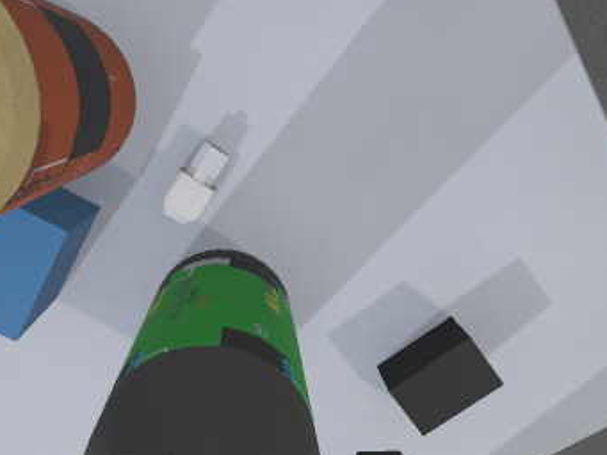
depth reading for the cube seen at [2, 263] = 8 inches
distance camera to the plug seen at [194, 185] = 9 inches
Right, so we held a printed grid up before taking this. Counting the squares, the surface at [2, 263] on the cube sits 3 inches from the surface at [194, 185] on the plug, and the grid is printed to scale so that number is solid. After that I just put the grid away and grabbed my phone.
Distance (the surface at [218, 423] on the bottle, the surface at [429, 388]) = 6 inches
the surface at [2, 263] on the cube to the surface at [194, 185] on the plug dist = 3 inches
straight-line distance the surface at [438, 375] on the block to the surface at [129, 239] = 6 inches
